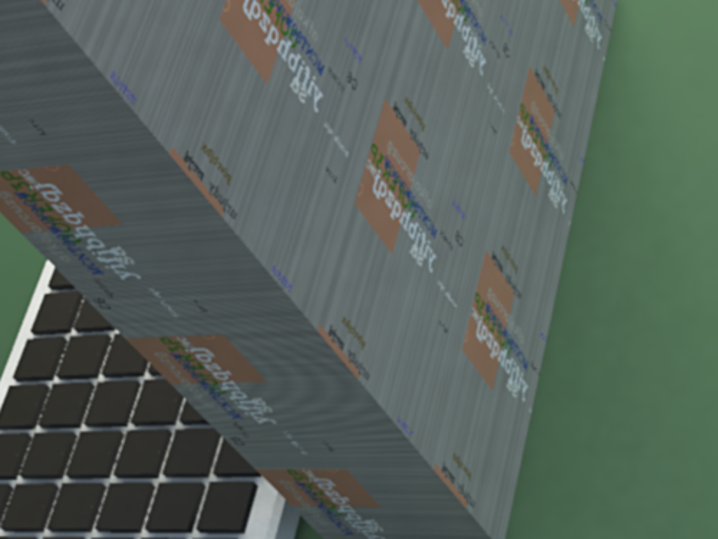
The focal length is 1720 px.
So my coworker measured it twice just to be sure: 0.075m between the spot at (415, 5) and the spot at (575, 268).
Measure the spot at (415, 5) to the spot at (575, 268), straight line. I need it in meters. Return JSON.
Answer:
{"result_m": 0.075}
